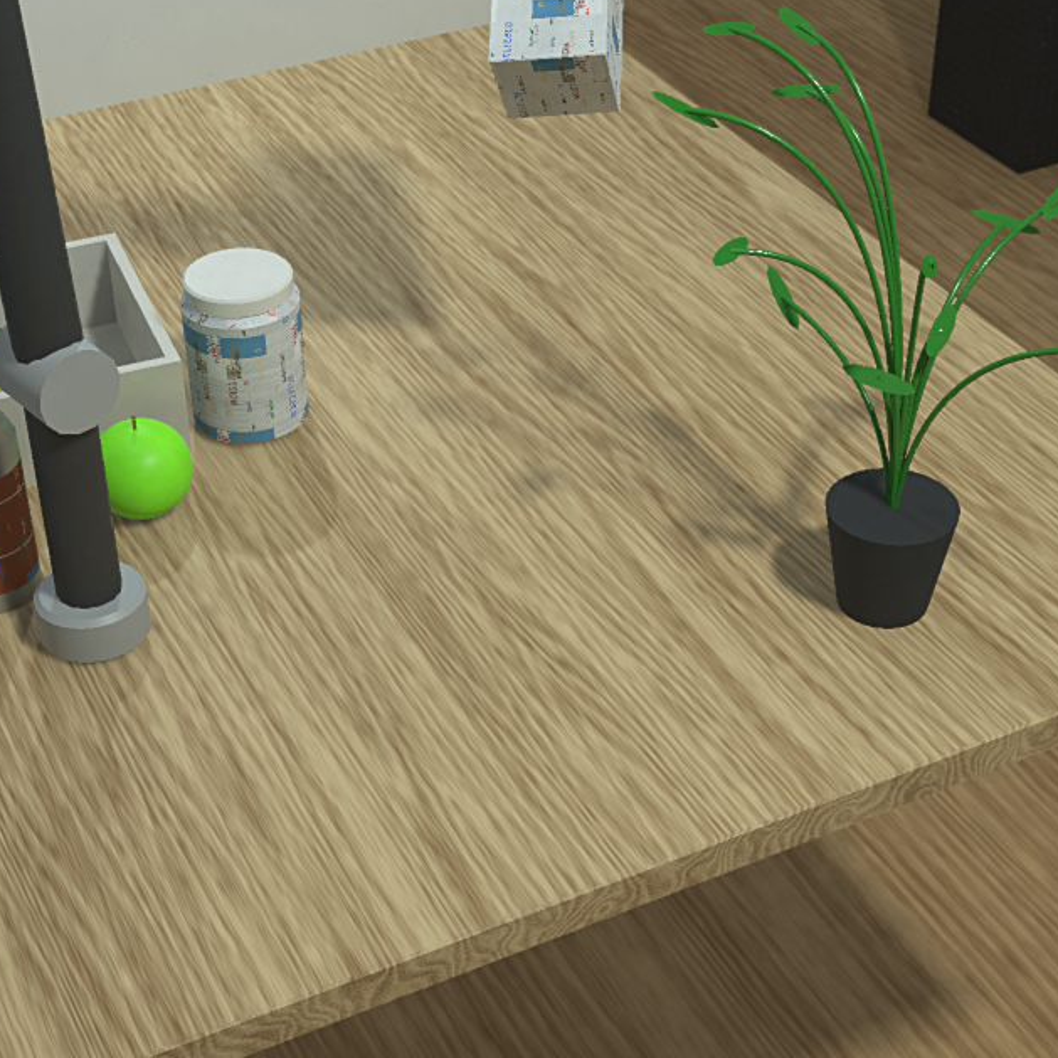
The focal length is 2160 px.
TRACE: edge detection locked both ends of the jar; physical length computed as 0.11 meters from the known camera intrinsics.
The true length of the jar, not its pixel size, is 0.11 meters.
